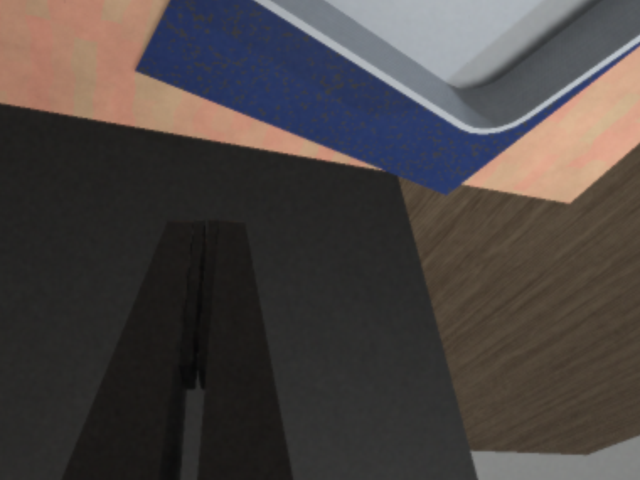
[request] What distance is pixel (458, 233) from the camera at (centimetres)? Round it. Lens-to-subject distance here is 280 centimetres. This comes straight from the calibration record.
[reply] 280 centimetres
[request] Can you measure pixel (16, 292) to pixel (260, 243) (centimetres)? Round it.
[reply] 37 centimetres
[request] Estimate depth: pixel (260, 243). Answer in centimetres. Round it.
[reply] 90 centimetres
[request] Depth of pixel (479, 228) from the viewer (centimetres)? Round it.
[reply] 278 centimetres
